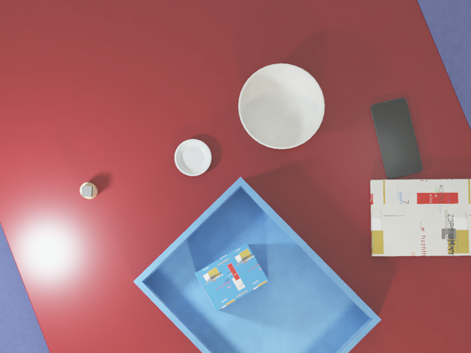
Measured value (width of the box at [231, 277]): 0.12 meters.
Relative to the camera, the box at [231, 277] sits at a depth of 2.6 meters.
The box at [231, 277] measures 0.12 meters across.
